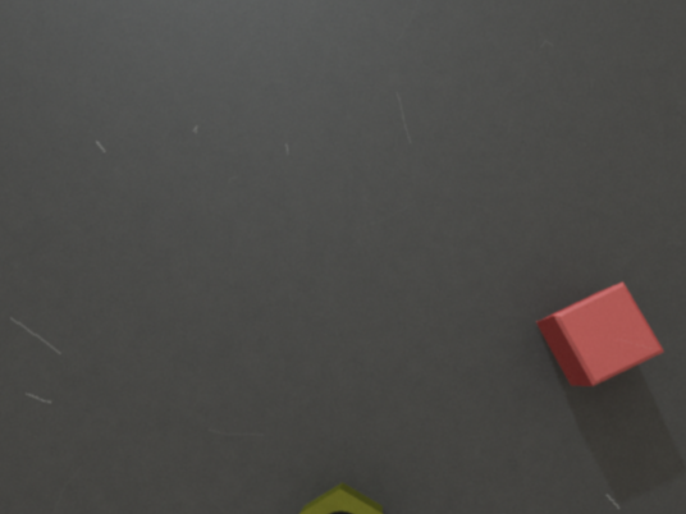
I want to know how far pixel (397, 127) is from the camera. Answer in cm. 22.7
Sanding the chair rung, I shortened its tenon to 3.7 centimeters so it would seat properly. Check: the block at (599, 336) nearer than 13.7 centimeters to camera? no
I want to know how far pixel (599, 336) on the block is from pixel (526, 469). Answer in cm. 5
